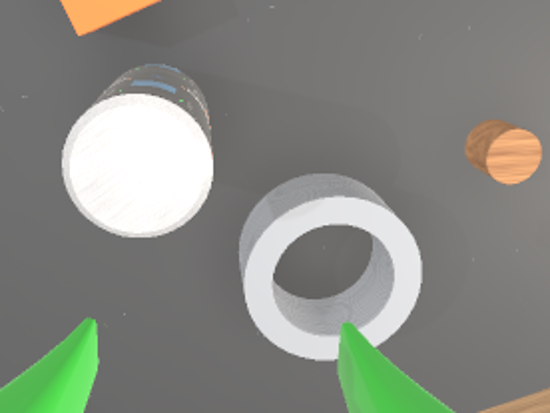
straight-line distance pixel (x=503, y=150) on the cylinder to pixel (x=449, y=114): 0.042 m
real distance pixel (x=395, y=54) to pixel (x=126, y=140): 0.199 m
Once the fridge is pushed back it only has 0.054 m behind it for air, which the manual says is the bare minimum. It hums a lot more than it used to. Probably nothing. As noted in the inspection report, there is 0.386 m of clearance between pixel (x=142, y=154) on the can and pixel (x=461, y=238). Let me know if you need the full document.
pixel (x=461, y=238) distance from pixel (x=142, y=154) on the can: 0.386 m
